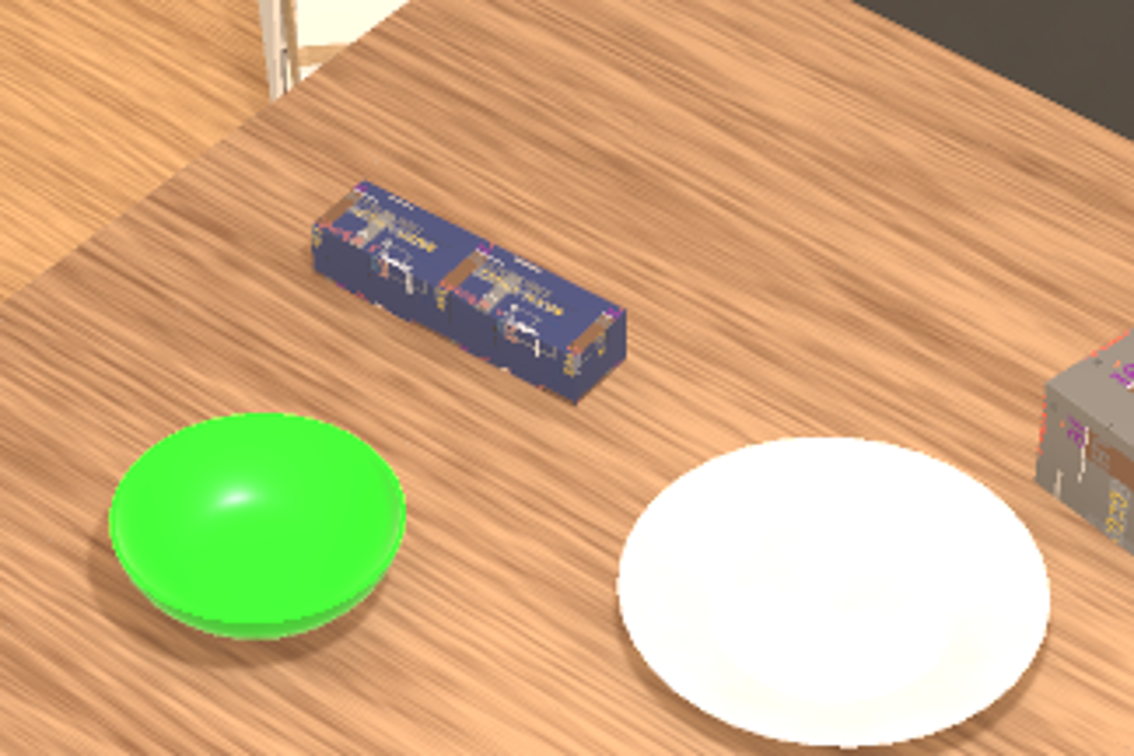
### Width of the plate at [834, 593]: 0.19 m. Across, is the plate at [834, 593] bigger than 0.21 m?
no

